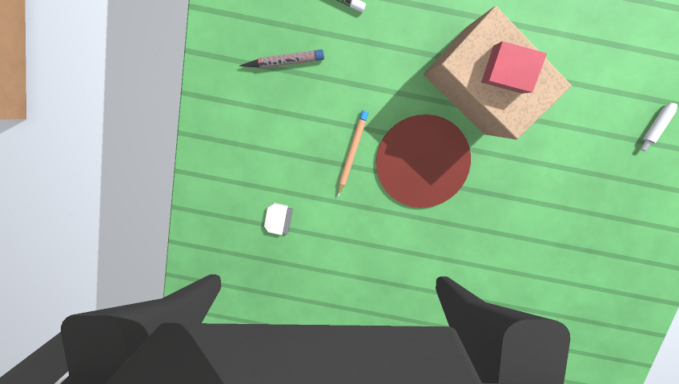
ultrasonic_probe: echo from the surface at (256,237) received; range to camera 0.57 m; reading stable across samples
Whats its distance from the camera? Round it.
It's 0.57 m, as stated.
